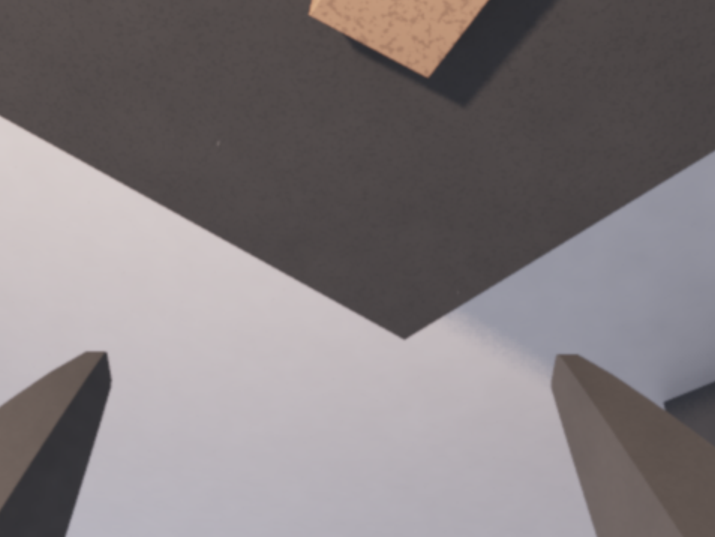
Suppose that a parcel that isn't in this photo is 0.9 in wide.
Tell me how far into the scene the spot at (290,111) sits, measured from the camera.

Approximately 19.5 in

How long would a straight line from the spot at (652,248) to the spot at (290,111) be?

Approximately 52.6 in

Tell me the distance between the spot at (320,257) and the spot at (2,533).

Approximately 20 in

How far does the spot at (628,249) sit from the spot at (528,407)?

Approximately 28.1 in

